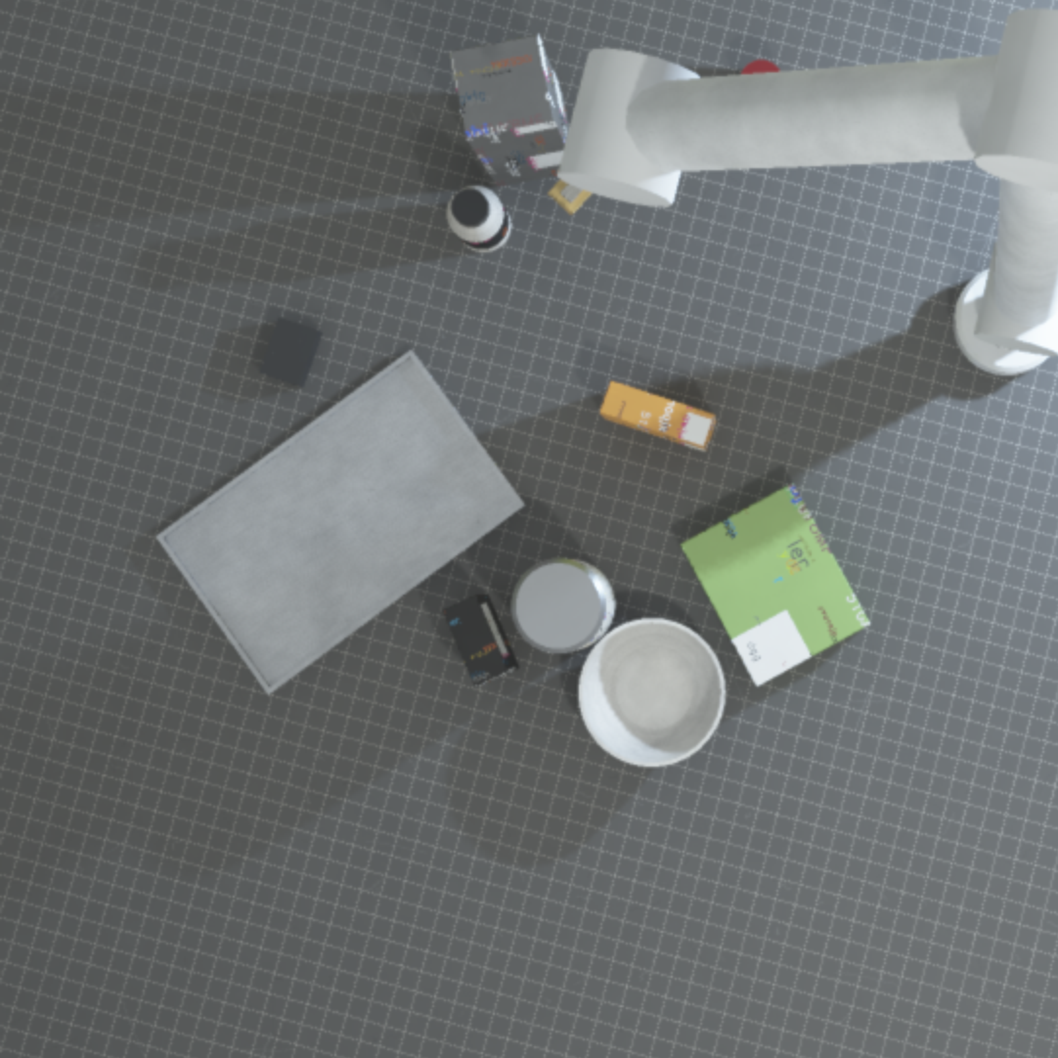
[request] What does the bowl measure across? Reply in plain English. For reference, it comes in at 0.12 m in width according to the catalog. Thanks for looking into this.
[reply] 0.12 m wide.
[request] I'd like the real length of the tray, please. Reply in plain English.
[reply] It's 0.27 m long.
